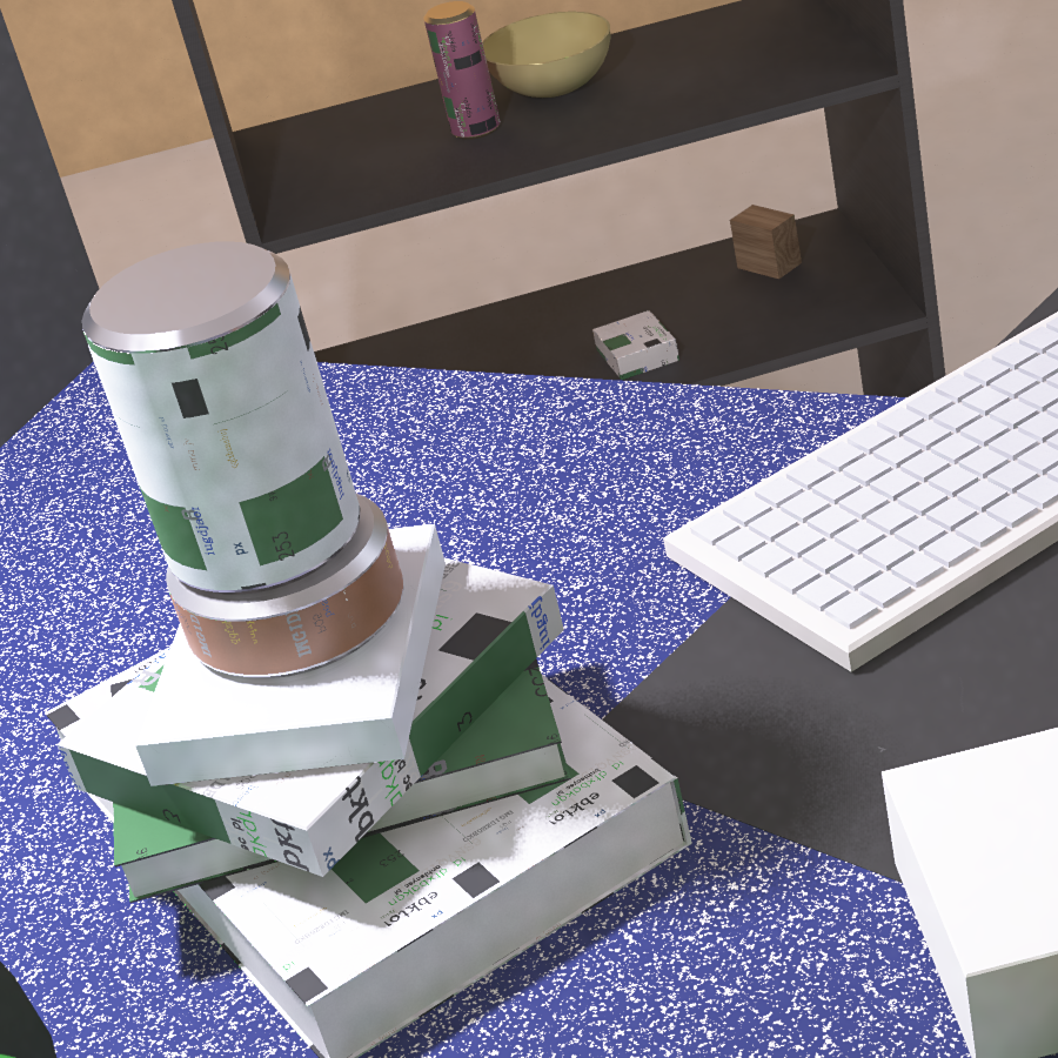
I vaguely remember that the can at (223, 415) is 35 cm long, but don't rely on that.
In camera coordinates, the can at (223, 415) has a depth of 76.3 cm.
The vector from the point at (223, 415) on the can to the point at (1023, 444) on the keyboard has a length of 40.6 cm.
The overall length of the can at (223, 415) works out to 12.6 cm.
